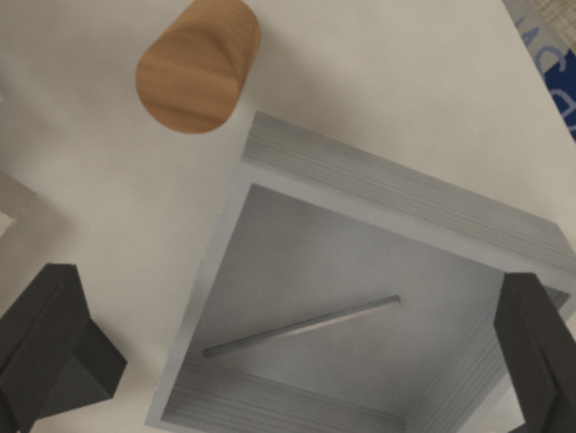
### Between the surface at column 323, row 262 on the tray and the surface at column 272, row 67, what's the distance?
7.5 centimeters

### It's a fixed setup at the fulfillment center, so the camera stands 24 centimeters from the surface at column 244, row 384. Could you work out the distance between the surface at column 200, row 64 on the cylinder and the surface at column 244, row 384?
15.3 centimeters

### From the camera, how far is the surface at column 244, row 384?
24 centimeters

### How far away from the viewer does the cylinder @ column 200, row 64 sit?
12.8 centimeters

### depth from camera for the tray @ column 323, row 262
21 centimeters

